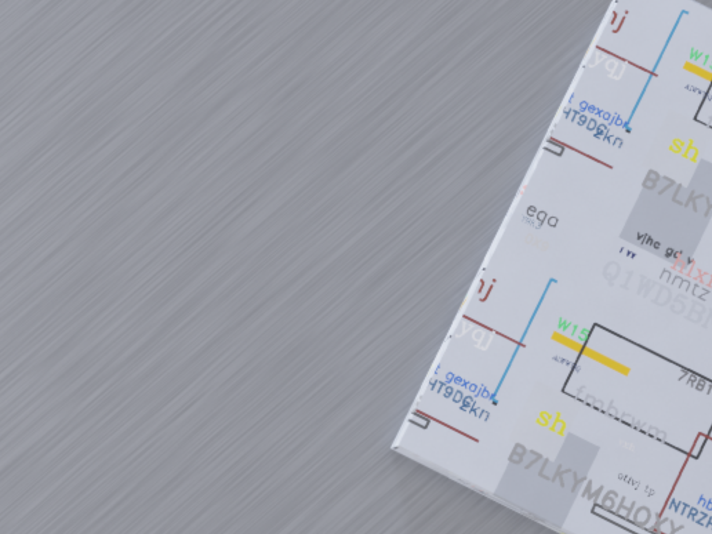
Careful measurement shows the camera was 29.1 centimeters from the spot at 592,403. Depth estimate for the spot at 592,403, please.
It's 29.1 centimeters away.
